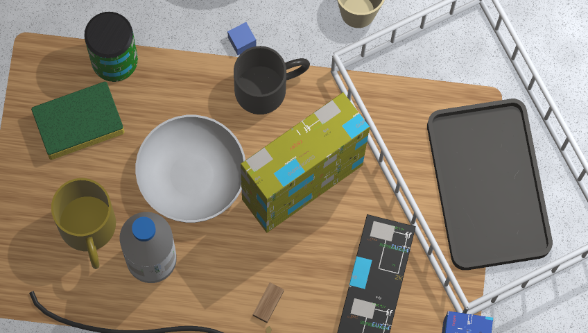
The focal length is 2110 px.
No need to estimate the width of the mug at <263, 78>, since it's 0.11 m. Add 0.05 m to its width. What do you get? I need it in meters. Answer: 0.16 m
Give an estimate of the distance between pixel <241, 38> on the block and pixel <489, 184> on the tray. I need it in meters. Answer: 0.55 m
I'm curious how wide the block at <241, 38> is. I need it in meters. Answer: 0.04 m
